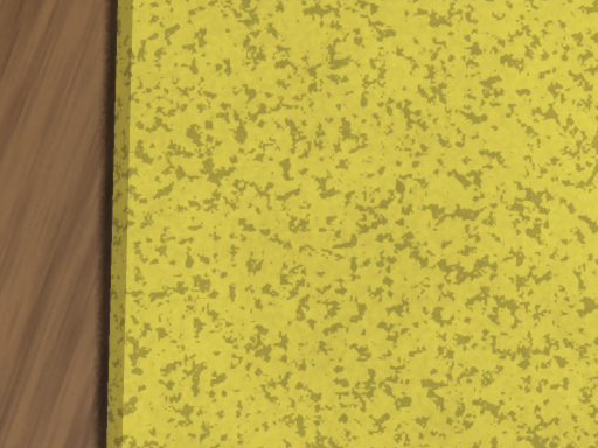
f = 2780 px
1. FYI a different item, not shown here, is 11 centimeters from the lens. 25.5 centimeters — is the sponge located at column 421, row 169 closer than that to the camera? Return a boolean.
false
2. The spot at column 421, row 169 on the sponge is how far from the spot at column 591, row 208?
2 centimeters
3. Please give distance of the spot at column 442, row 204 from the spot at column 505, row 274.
1.1 centimeters
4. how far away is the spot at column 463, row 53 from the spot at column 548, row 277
2.8 centimeters
